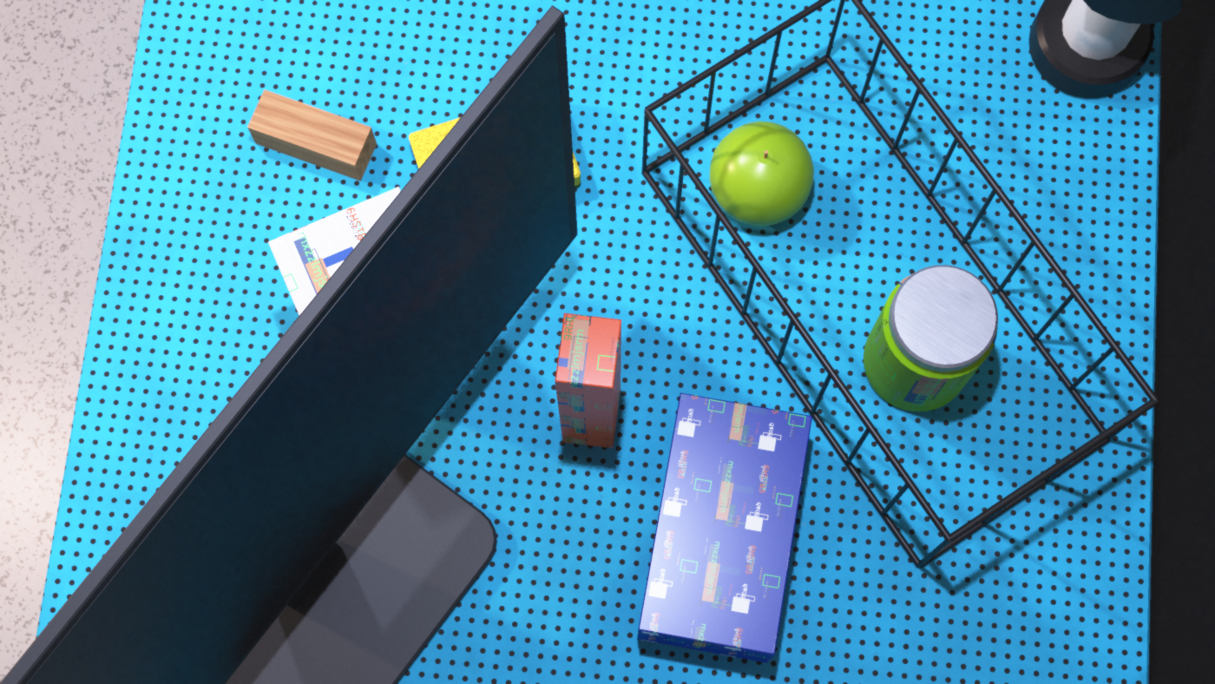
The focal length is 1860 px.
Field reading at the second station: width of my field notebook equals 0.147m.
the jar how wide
0.076m
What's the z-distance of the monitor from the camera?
1.114m
